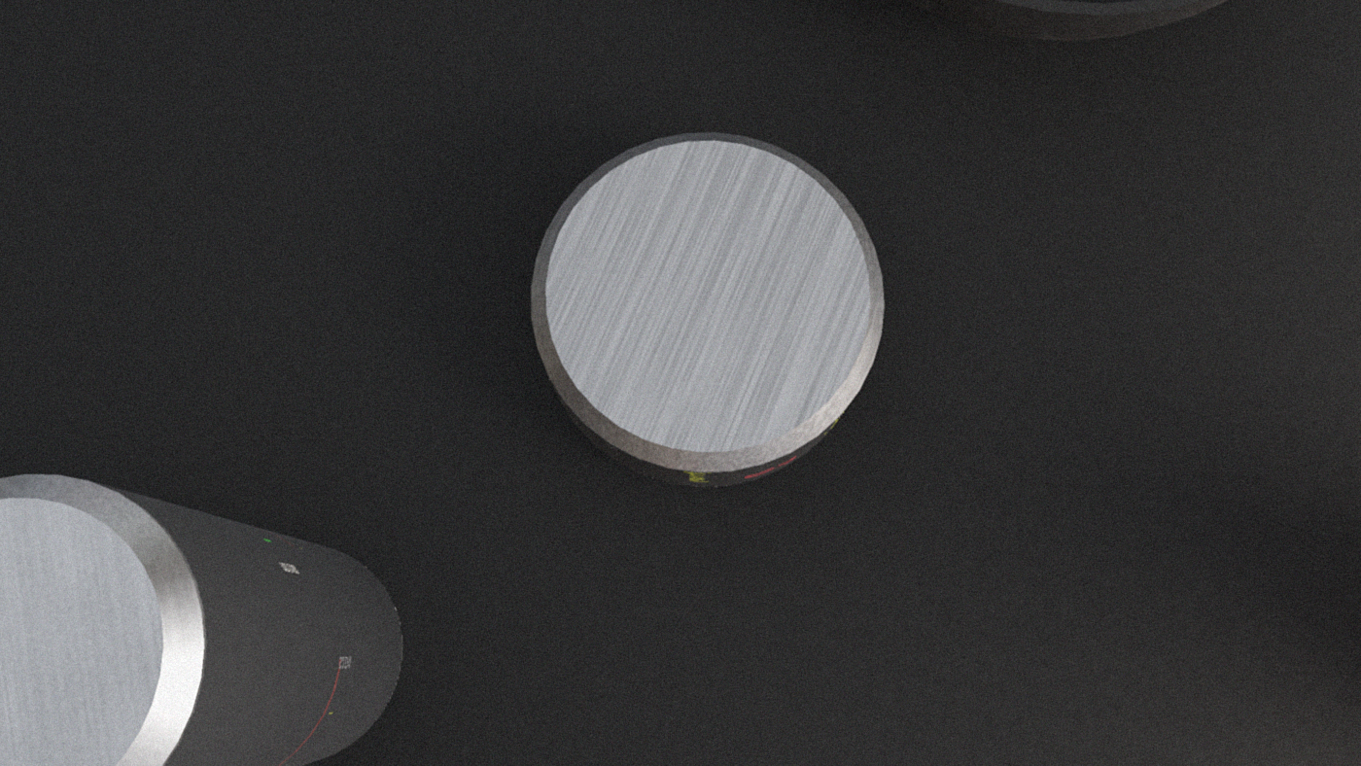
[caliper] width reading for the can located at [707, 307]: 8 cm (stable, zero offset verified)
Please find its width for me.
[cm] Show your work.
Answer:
Physical span ≈ 8.0 cm, as given
So the width is 8.0 cm.
